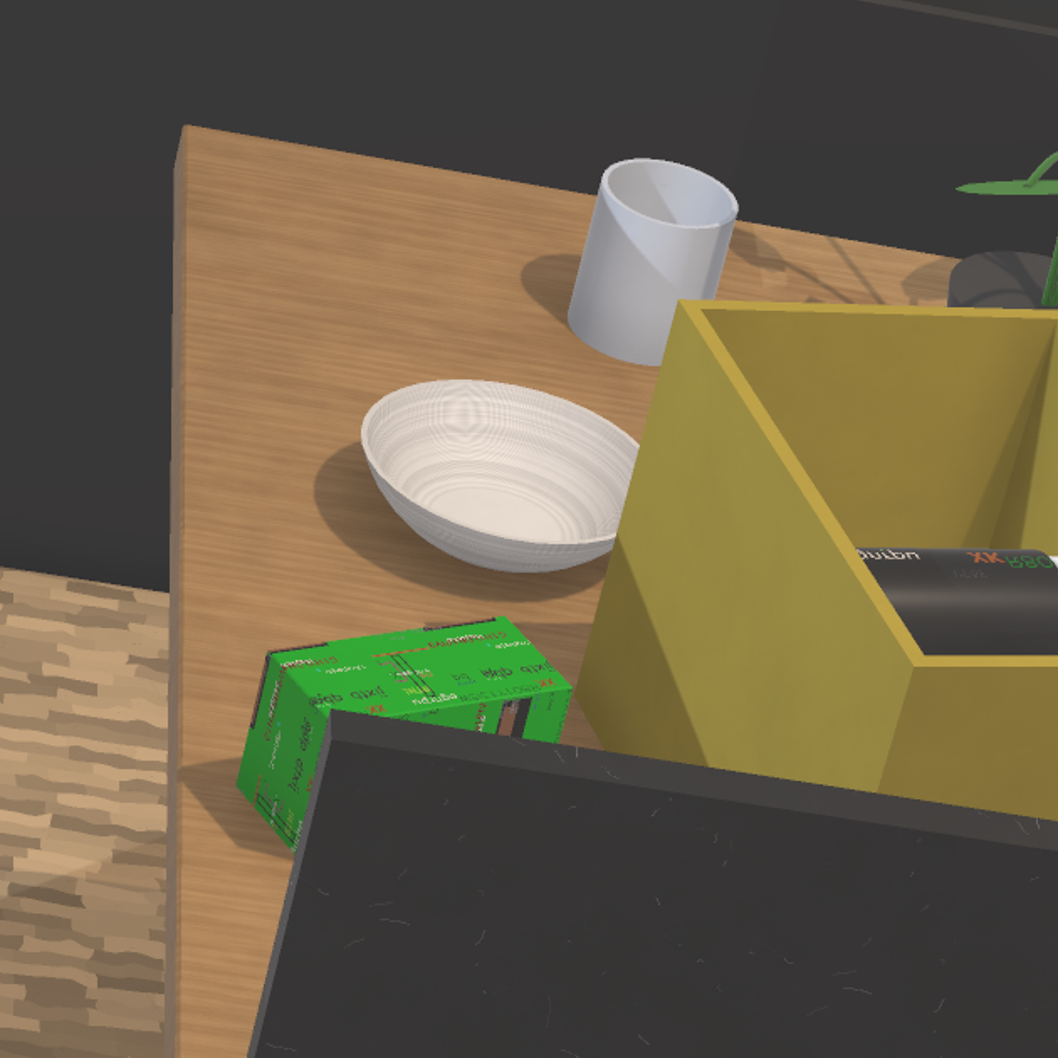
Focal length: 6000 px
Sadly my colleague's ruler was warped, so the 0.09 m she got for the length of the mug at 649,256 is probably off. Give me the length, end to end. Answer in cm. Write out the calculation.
Distance from the camera ≈ 316.1 cm
Edges: (626, 359), (678, 163)
Apparent span = √((678 - 626)² + (359 - 163)²) = 203 px
Physical span = distance from the camera × apparent span / focal length = 316.1 × 203 / 6000 = 10.7 cm
